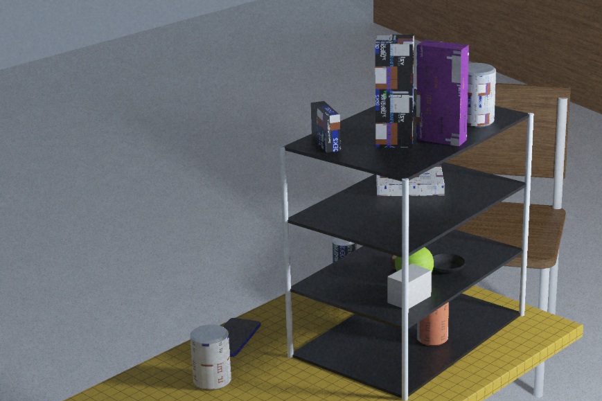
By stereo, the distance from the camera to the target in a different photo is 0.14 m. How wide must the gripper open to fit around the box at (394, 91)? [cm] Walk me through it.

Depth ≈ 247.0 cm
Edge pixels: (375, 91), (413, 91)
Size in pixels = 413 − 375 = 38 px
Focal length ≈ 1340 px
Actual size = depth × size in pixels / focal length = 247.0 × 38 / 1340 = 7.0 cm
